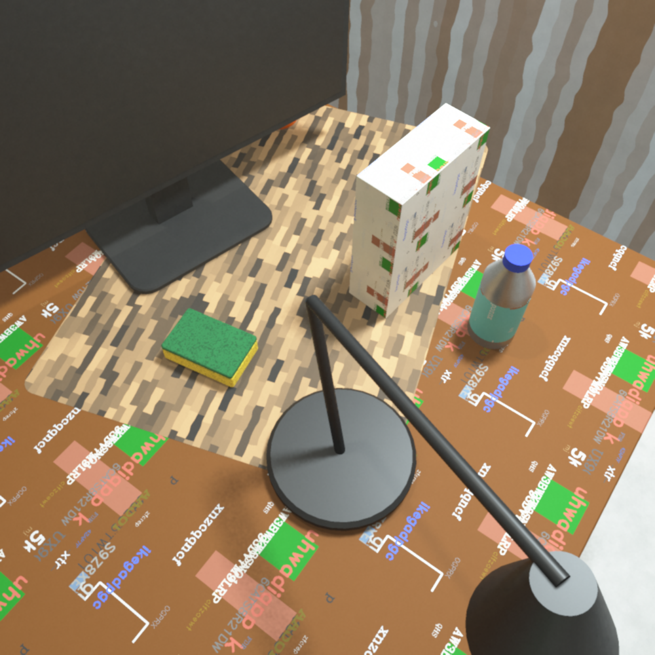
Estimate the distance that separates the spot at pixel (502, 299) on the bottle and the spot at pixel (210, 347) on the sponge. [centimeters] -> approximately 34 centimeters
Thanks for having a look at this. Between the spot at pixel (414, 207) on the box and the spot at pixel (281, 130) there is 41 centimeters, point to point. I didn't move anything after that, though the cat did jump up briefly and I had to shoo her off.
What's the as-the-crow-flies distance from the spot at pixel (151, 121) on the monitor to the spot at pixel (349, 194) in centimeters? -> approximately 30.6 centimeters
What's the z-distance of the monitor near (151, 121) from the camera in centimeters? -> approximately 80.7 centimeters
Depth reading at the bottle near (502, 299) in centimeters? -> approximately 77.1 centimeters
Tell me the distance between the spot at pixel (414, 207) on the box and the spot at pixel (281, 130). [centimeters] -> 41 centimeters
